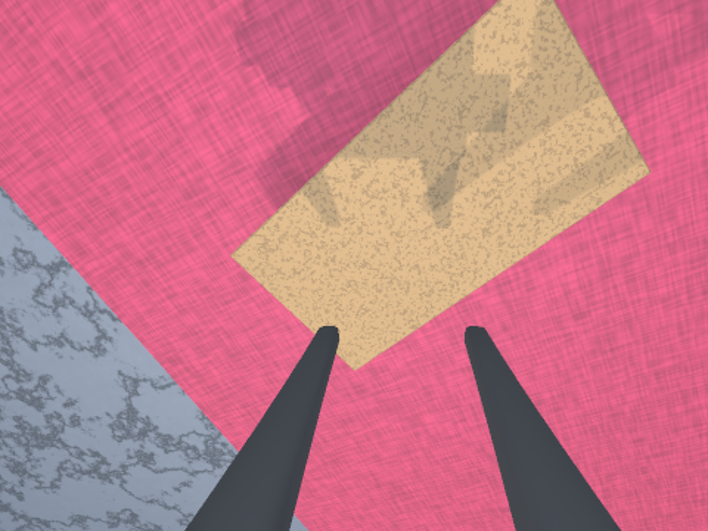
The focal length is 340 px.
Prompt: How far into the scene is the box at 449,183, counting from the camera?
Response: The depth is 136 millimetres.

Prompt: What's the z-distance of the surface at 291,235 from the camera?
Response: Approximately 157 millimetres.

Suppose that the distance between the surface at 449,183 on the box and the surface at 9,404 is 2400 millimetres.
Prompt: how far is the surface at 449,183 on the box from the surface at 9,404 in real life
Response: I get 2400 millimetres.

